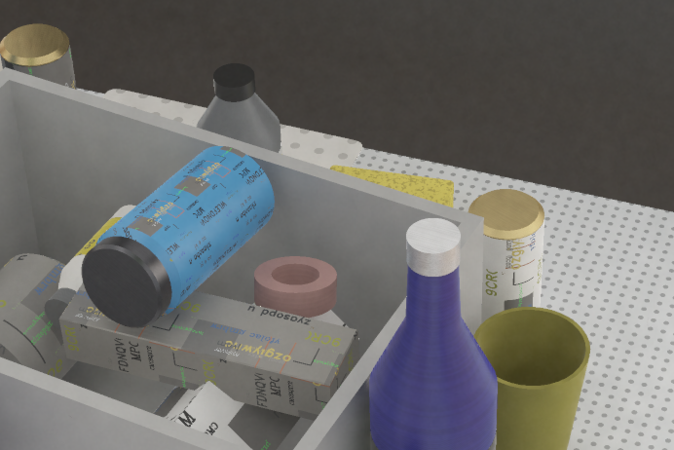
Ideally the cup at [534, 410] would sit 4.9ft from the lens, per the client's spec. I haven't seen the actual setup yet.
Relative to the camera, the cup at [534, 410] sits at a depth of 4.3ft.
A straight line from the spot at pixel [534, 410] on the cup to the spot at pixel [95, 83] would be 2.4ft long.
